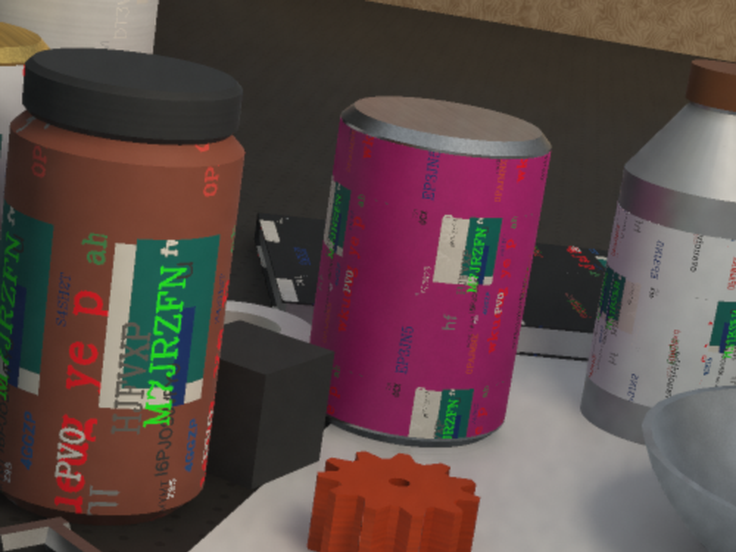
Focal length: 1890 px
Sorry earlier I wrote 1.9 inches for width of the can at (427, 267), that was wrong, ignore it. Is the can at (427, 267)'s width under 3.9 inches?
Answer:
yes
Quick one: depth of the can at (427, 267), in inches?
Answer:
25
